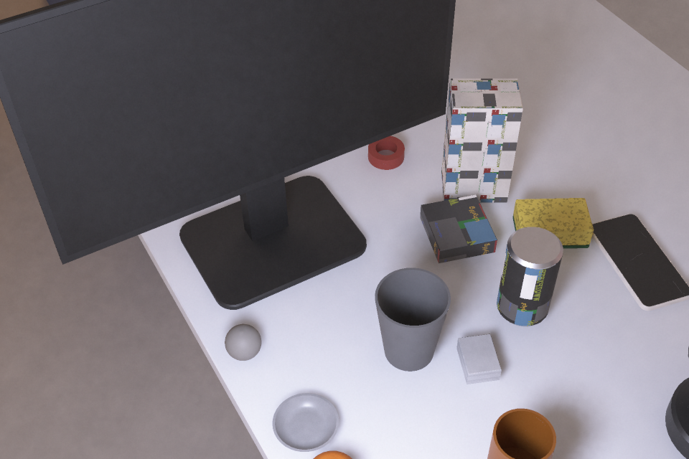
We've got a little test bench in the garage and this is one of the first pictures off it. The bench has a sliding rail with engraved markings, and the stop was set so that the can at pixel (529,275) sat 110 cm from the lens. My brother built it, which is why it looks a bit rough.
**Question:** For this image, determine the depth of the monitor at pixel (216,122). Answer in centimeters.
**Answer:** roughly 107.8 cm

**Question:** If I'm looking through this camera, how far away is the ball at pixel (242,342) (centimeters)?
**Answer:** roughly 111.9 cm

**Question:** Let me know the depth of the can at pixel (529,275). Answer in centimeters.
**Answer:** 110 cm

